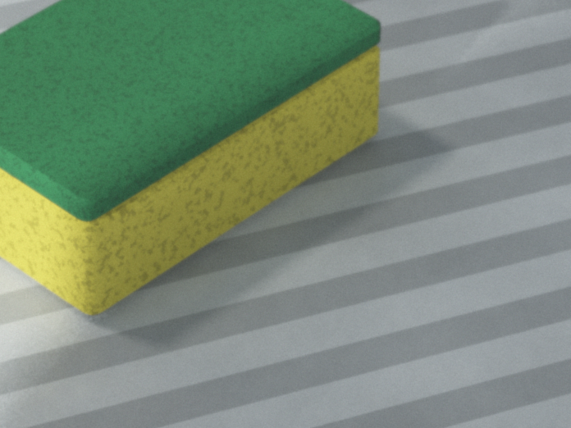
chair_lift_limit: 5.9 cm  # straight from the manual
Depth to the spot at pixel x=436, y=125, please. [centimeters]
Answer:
About 60.8 cm
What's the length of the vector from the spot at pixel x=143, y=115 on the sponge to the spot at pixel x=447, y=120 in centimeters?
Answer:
About 8.4 cm
